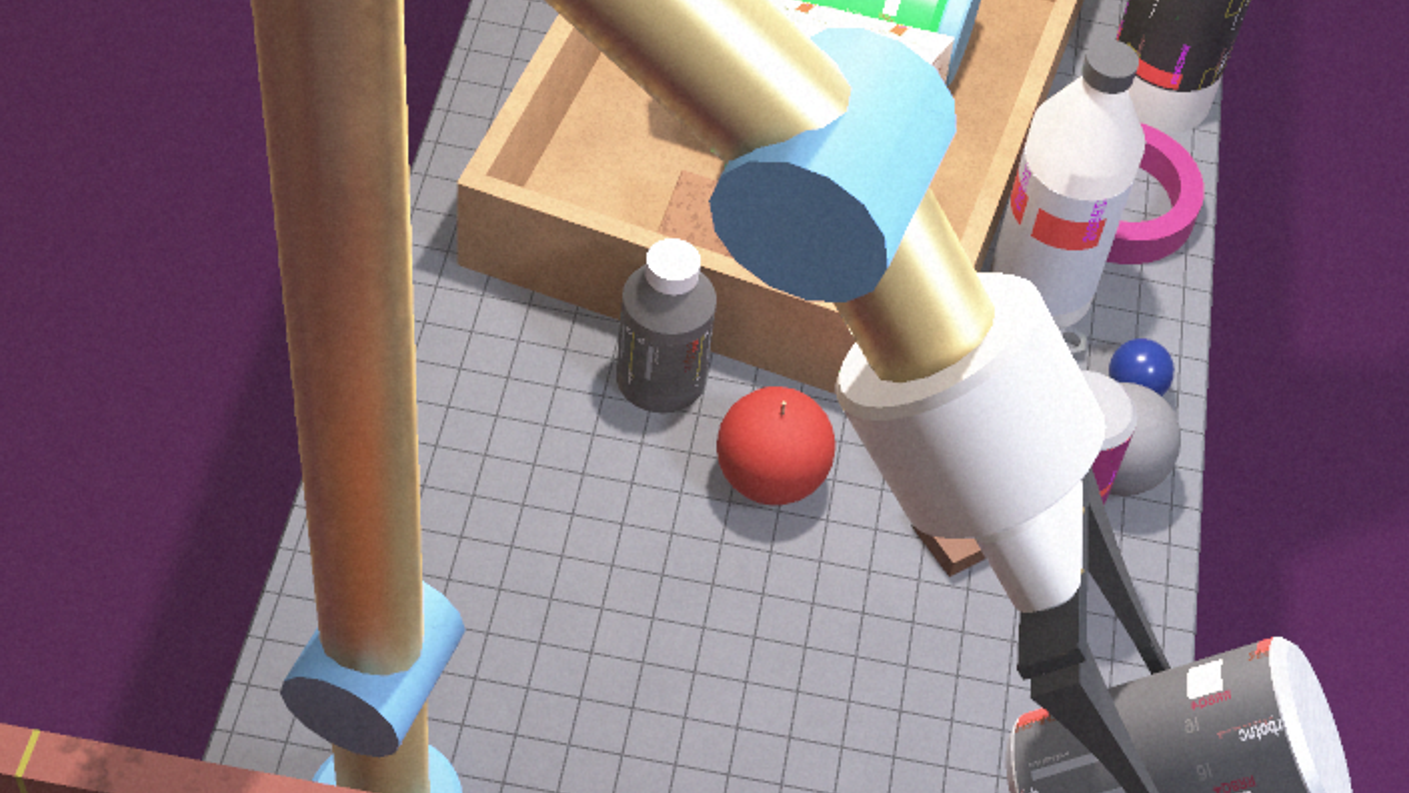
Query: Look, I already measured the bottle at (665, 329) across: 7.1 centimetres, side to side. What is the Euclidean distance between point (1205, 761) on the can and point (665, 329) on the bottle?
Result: 76.4 centimetres
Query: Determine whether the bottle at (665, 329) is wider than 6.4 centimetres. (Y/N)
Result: Y.
